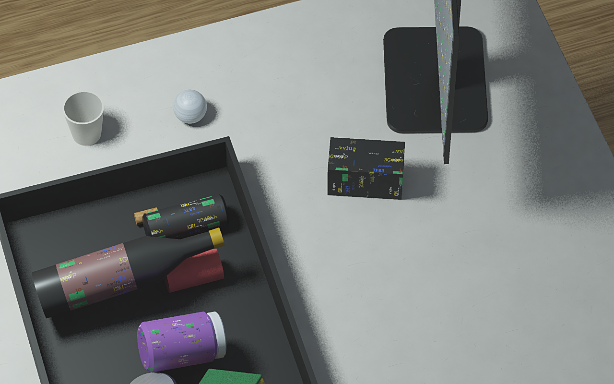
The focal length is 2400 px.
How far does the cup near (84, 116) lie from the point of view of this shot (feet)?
Approximately 13.1 feet.
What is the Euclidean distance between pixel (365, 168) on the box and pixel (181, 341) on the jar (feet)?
Approximately 1.5 feet.
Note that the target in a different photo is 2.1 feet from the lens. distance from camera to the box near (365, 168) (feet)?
Approximately 12.7 feet.
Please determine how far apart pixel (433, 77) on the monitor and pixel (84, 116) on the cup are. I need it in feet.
Approximately 1.9 feet.
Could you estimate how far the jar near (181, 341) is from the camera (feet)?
Approximately 12 feet.
